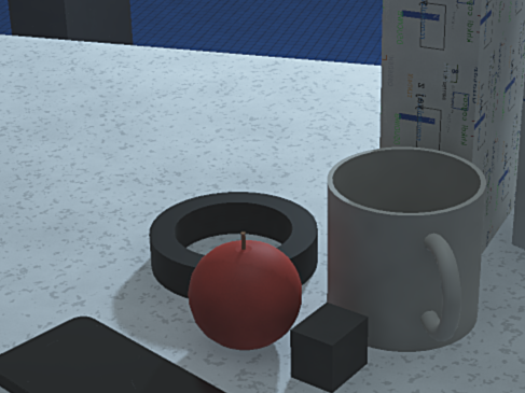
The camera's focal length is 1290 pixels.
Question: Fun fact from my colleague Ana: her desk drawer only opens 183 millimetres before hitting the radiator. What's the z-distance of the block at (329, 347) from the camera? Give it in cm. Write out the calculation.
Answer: True size ~ 4.4 cm
Edge pixels: (290, 347), (366, 349)
Size in the image = sqrt((366 - 290)**2 + (349 - 347)**2) = 76 px
Depth = focal length * true size / size in the image = 1290 * 4.4 / 76 = 74.7 cm
